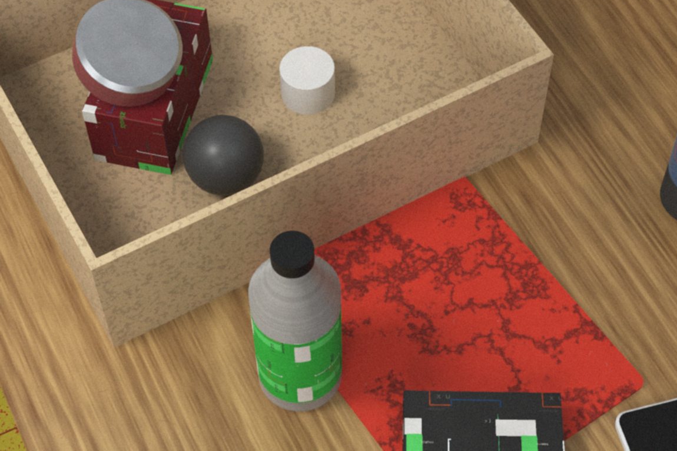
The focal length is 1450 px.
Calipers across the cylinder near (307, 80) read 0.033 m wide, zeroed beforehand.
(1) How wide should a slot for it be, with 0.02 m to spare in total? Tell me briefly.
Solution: That comes to 0.053 m.
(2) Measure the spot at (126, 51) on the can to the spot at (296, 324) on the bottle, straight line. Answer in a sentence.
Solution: The segment joining the spot at (126, 51) on the can and the spot at (296, 324) on the bottle has a length of 0.208 m.
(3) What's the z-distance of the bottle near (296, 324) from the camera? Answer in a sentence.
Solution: Relative to the camera, the bottle near (296, 324) sits at a depth of 0.716 m.
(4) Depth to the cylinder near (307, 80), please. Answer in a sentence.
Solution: The z-distance from the camera to the cylinder near (307, 80) is 0.887 m.
